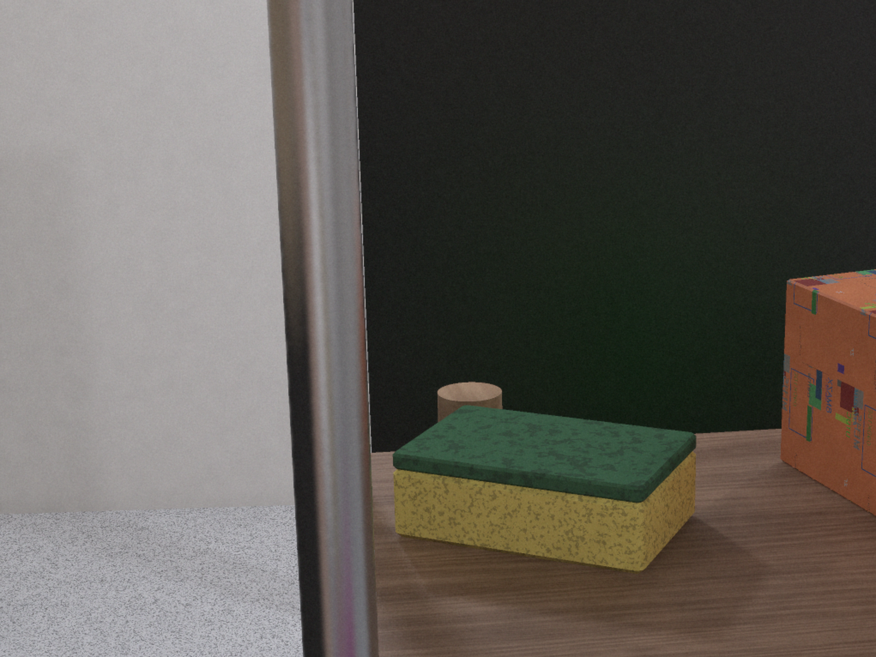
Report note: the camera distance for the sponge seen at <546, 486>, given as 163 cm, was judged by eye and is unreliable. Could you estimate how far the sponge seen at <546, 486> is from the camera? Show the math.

True size ≈ 11.0 cm
Edges: (395, 470), (694, 506)
Size in the image = √((694 - 395)² + (506 - 470)²) = 301 px
Focal length ≈ 1670 px
Depth = focal length × true size / size in the image = 1670 × 11.0 / 301 = 61.0 cm
